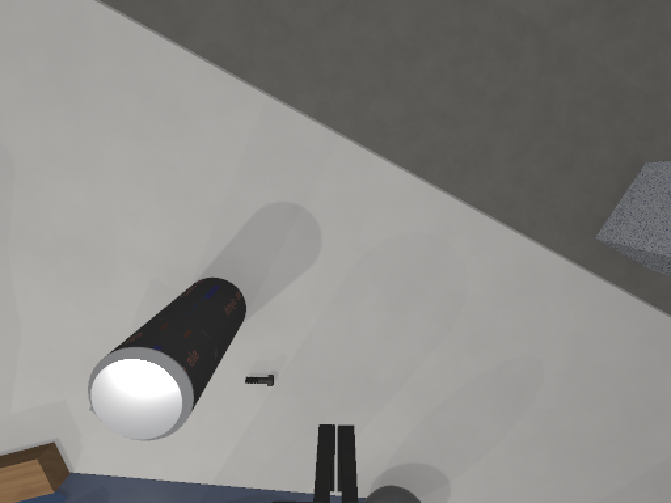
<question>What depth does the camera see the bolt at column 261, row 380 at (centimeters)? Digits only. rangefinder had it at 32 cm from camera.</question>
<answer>32</answer>
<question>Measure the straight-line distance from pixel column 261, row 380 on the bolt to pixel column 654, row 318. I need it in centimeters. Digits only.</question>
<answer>34.9</answer>
